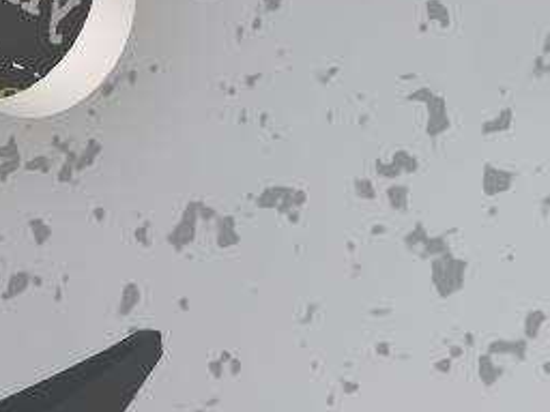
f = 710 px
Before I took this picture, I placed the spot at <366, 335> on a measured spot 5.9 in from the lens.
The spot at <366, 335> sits 5.9 in from the camera.
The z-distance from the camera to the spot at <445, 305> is 5.6 in.
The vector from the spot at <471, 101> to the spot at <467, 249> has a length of 1.3 in.
